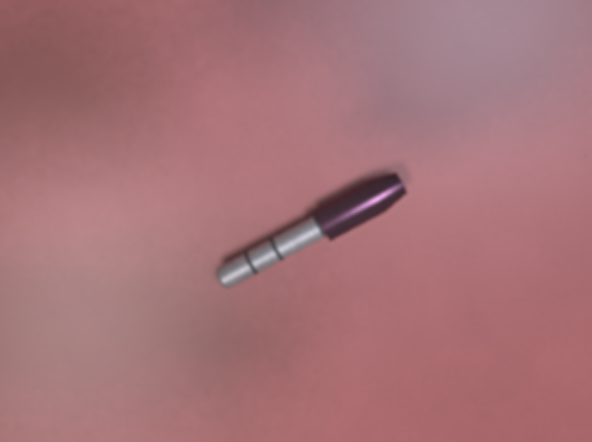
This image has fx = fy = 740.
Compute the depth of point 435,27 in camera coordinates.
18.5 cm or so.
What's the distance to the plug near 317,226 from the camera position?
The depth is 18.7 cm.
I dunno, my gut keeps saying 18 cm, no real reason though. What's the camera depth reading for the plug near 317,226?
The plug near 317,226 sits about 18.7 cm away.
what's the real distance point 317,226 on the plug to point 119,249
The distance is about 5.3 cm.
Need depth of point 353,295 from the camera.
Maybe 20 cm.
